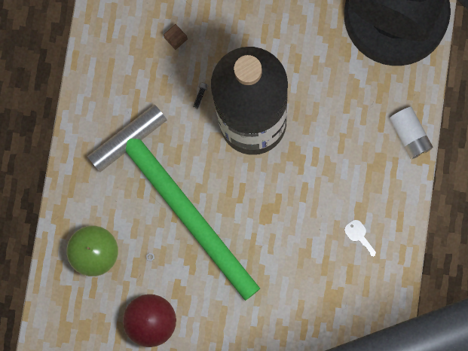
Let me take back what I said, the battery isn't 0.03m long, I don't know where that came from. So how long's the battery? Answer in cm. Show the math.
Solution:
Distance from the camera ~ 175.3 cm
Edges: (400, 111), (422, 154)
Size in pixels = sqrt((422 - 400)**2 + (154 - 111)**2) = 48 px
Focal length ~ 1360 px
True size = distance from the camera * size in pixels / focal length = 175.3 * 48 / 1360 = 6.2 cm
